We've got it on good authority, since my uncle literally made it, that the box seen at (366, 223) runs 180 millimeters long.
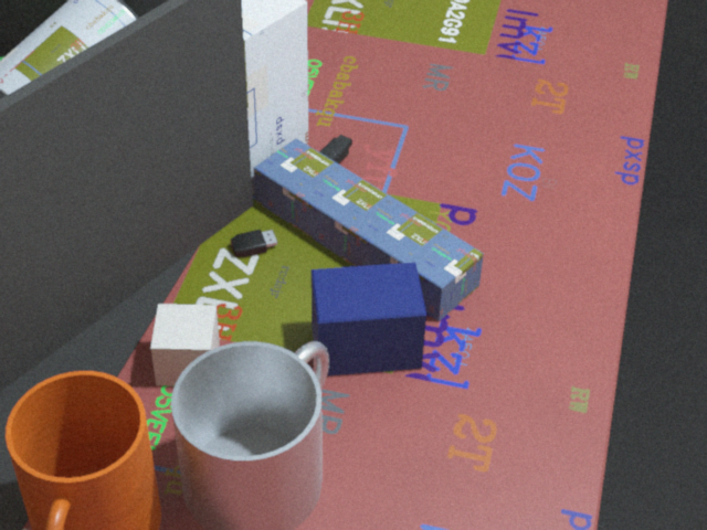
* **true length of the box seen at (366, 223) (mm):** 180
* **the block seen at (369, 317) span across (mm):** 72
